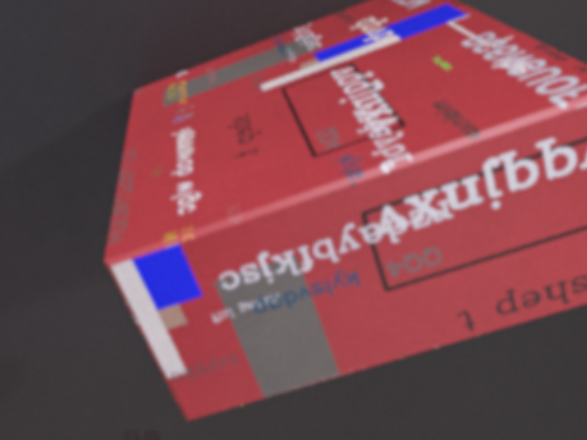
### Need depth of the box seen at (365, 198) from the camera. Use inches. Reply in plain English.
The distance between the lens and the box seen at (365, 198) is 3.8 inches.

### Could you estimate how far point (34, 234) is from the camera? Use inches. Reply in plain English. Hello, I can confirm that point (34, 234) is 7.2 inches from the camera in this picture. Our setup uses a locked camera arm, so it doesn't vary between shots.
In camera coordinates, point (34, 234) has a depth of 7.2 inches.

